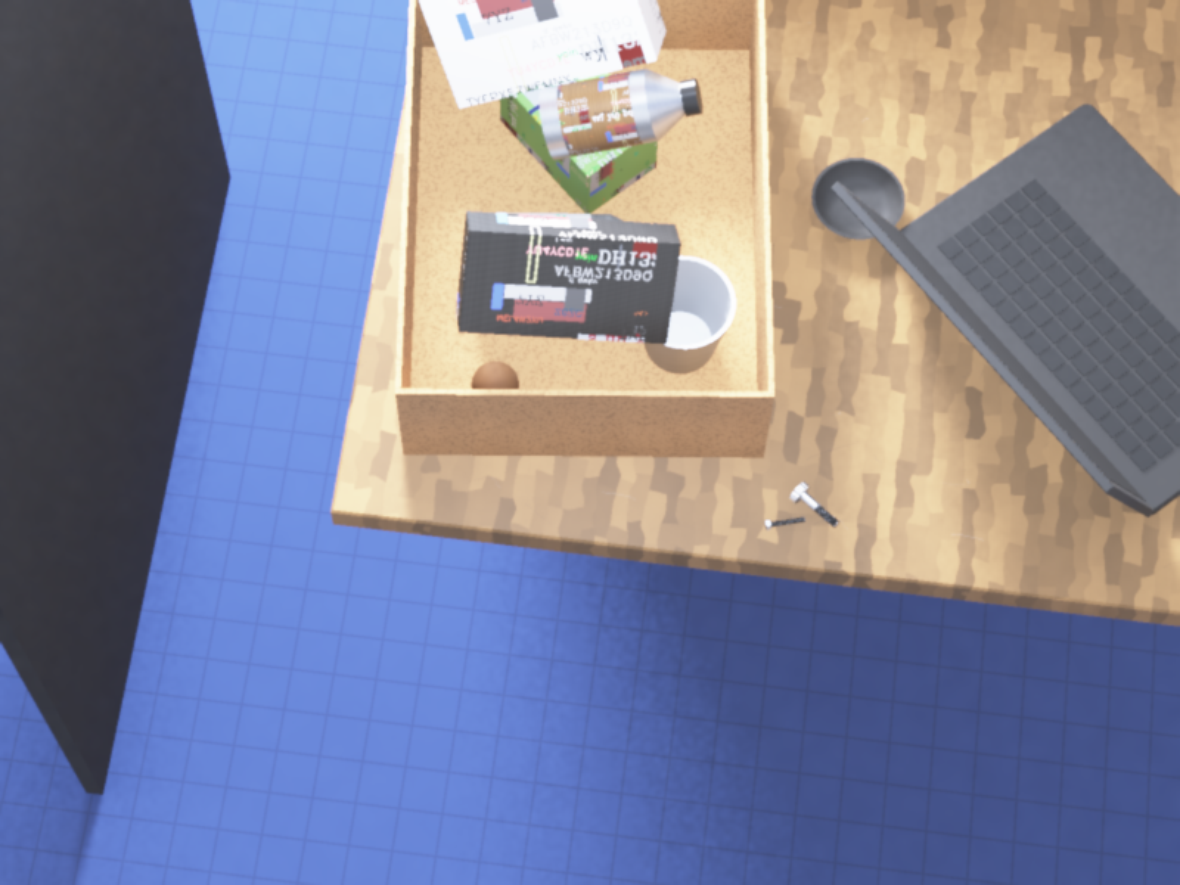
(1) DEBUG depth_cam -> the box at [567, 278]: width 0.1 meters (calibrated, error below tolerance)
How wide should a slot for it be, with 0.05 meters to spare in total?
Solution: 0.15 meters.
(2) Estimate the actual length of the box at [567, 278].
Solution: ~0.18 meters.
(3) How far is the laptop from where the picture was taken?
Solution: ~2.36 meters.
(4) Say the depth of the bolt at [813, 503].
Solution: ~2.28 meters.
